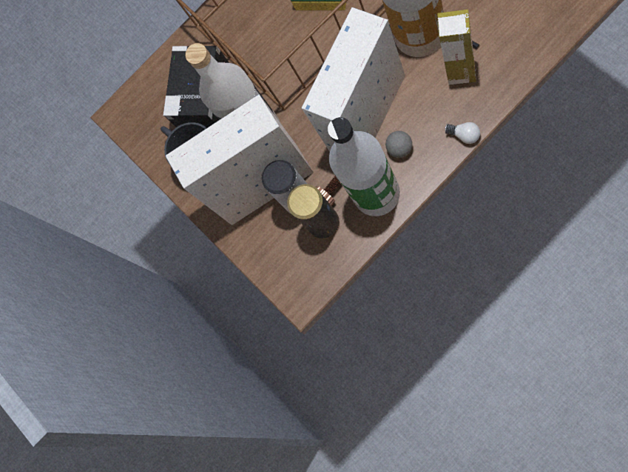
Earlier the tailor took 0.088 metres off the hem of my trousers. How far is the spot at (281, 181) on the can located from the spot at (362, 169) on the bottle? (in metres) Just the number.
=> 0.153
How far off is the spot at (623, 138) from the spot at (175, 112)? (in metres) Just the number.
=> 1.238
